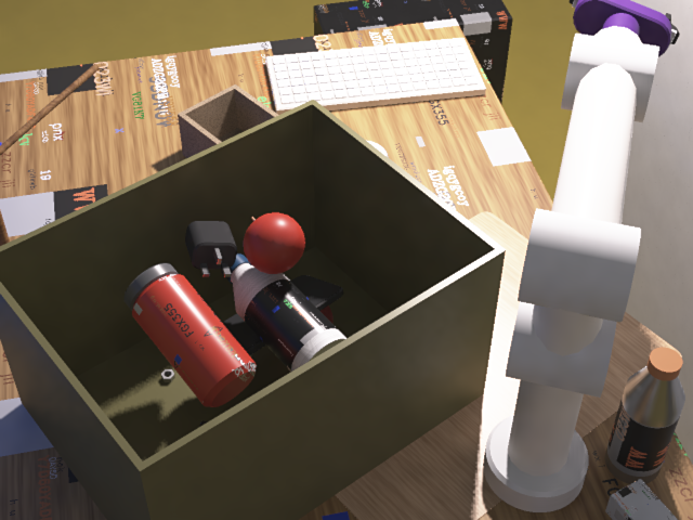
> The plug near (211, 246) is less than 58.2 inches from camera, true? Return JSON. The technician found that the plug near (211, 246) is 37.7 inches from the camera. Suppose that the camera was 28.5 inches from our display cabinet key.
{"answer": true}
